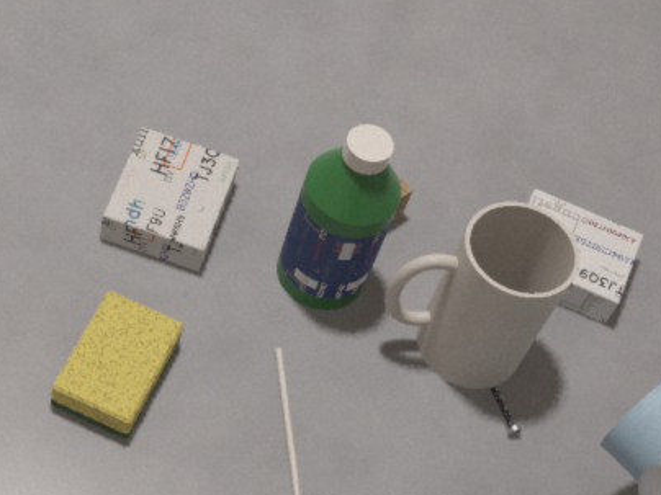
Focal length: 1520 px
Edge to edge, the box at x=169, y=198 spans 0.07 m.
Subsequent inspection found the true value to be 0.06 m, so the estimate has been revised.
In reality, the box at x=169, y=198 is 0.06 m wide.
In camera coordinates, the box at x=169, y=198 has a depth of 0.87 m.
